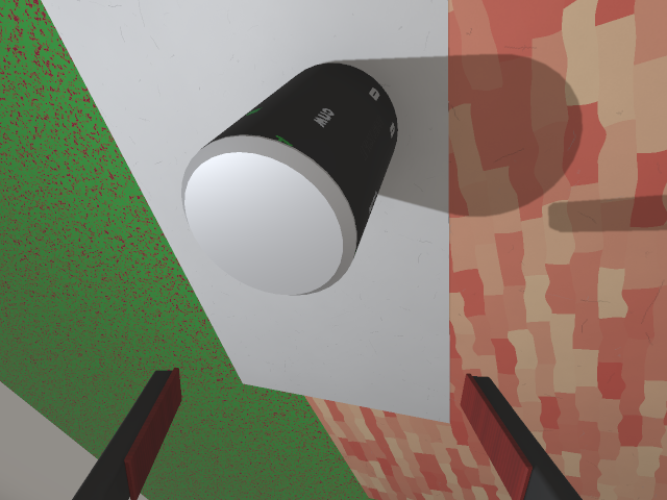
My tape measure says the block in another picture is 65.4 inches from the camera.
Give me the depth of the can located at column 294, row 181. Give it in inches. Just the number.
4.9
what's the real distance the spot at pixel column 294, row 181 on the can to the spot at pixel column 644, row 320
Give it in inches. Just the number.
9.9
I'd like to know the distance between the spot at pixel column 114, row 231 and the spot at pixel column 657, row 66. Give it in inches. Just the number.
67.6
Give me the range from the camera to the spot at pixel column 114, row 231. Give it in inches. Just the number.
59.8
